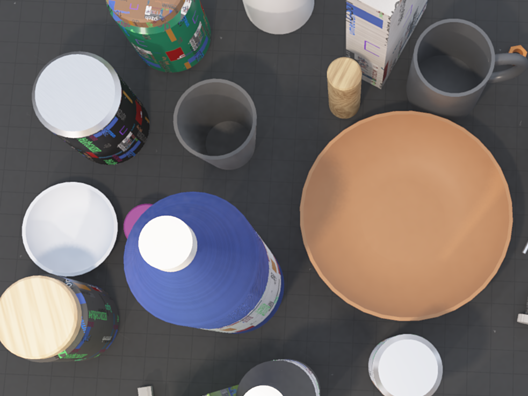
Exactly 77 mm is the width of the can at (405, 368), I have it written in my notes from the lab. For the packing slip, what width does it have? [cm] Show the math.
Physical size = 7.7 cm (from the question)
There's nothing to calculate: the width is 7.7 cm.
